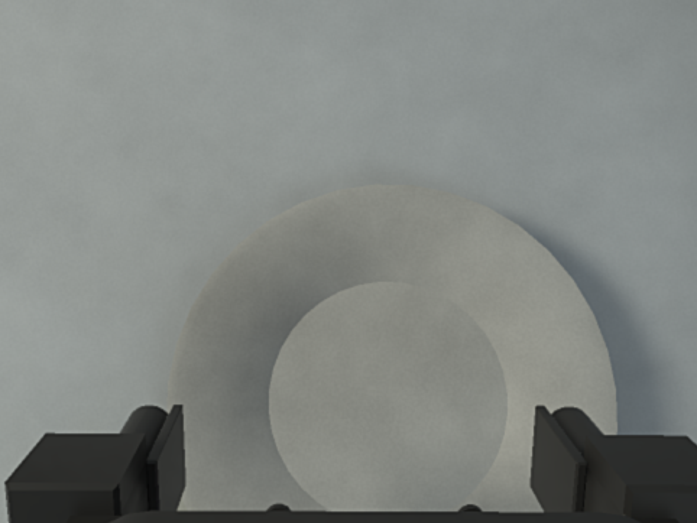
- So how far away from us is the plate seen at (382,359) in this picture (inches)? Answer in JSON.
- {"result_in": 9.1}
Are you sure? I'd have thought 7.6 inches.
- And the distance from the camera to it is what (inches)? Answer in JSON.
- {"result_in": 9.1}
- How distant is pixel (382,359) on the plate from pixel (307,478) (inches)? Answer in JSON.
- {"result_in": 1.9}
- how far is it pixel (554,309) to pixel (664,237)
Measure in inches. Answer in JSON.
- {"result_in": 2.2}
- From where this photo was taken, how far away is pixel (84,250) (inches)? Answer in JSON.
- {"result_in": 9}
